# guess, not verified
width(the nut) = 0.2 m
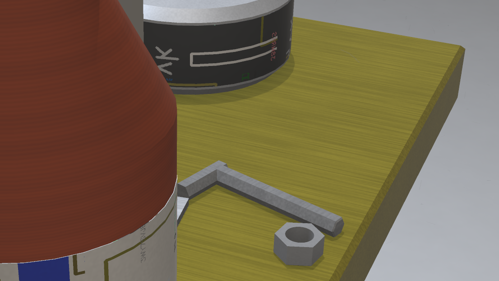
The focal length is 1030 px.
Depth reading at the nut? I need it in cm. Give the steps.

Physical size ≈ 1.5 cm
Endpoints: (274, 243), (323, 245)
Apparent size = √((323 − 274)² + (245 − 243)²) = 49 px
Distance from the camera = focal length × physical size / apparent size = 1030 × 1.5 / 49 = 31.5 cm
